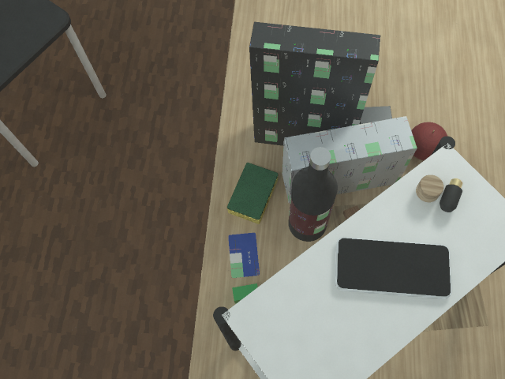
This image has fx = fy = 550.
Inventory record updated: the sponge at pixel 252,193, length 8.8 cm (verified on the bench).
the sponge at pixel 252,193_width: 5.6 cm
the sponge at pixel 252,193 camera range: 86.1 cm
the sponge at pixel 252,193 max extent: 8.8 cm
